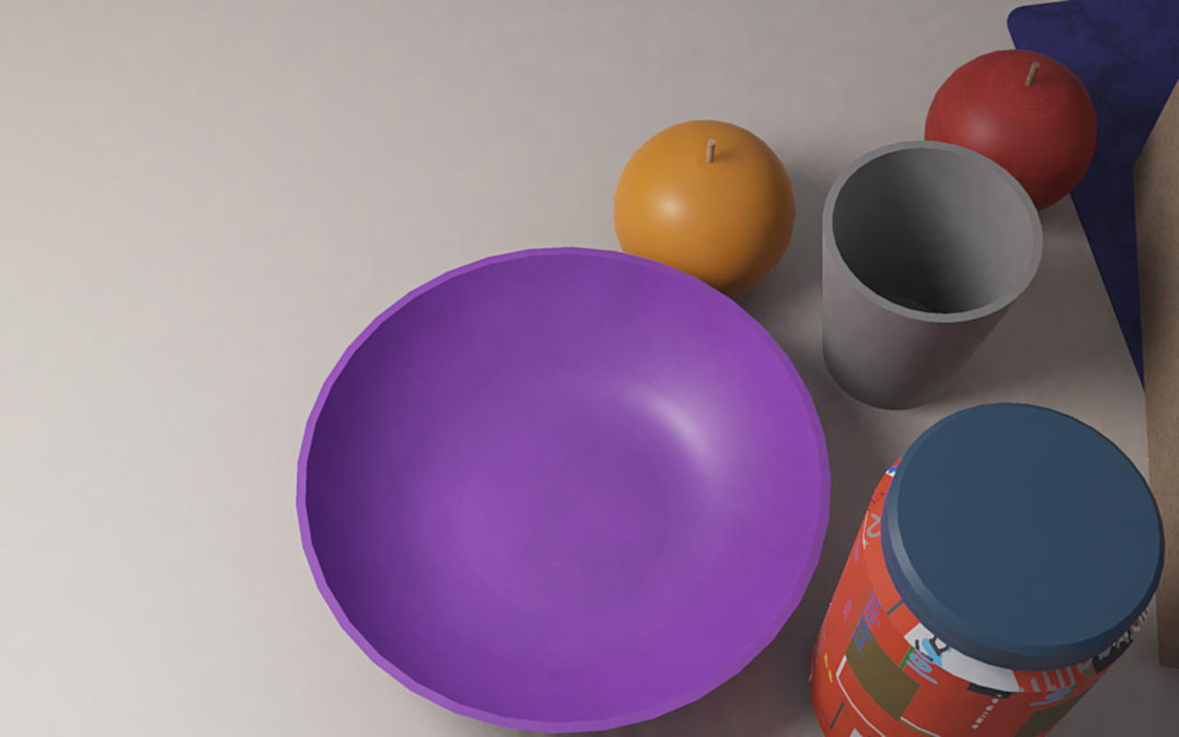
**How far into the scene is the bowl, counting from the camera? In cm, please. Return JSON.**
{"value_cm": 52.4}

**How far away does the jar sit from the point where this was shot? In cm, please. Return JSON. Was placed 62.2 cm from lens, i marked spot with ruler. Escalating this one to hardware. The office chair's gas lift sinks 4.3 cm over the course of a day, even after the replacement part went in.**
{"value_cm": 62.2}

